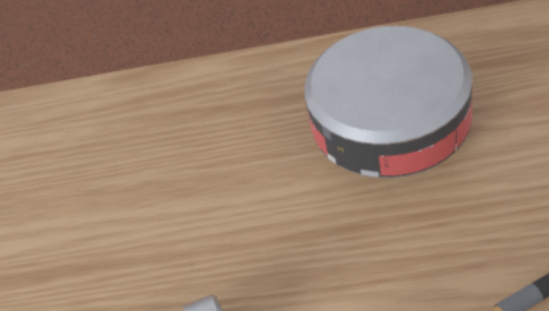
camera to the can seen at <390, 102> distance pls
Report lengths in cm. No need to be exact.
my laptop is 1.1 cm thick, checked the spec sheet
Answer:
The can seen at <390, 102> sits about 40 cm away.
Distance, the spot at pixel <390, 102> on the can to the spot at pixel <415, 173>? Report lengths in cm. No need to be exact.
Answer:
About 4 cm apart.
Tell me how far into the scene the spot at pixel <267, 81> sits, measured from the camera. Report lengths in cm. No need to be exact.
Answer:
Approximately 48 cm.
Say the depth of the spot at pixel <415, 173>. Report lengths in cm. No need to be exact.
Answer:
Close to 40 cm.
